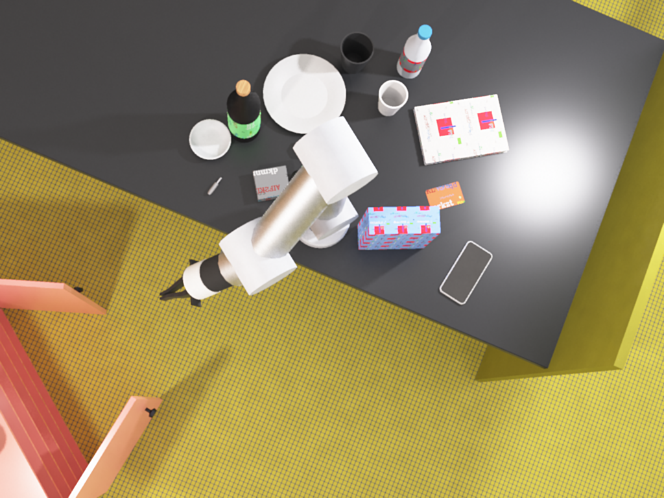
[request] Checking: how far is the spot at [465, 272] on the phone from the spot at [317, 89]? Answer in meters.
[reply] 0.58 metres.
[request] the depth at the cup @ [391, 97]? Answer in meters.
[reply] 2.32 metres.
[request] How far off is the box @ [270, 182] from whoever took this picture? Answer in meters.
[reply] 2.25 metres.
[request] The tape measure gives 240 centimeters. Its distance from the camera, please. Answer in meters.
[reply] 2.4 metres.
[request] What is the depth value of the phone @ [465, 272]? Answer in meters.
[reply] 2.42 metres.
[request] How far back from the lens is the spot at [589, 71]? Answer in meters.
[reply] 2.55 metres.
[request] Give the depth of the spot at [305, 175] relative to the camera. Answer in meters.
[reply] 1.8 metres.
